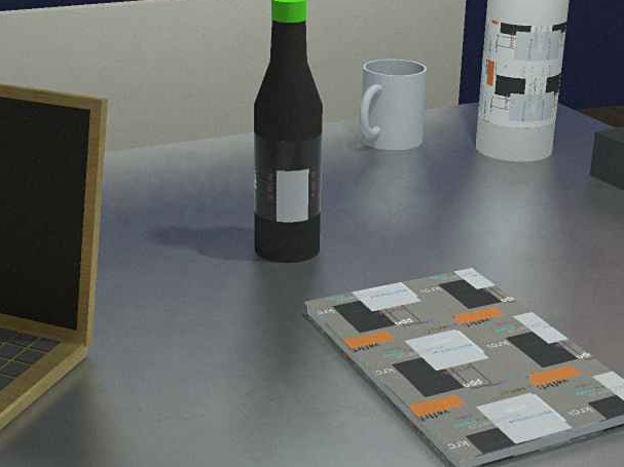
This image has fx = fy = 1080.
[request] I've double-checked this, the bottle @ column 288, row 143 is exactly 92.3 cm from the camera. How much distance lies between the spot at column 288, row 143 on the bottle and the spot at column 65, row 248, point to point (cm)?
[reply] 22.2 cm
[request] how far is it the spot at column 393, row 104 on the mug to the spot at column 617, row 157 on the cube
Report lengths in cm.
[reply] 25.5 cm
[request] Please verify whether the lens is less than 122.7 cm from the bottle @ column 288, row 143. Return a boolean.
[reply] true
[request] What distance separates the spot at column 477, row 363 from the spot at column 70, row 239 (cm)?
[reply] 31.3 cm
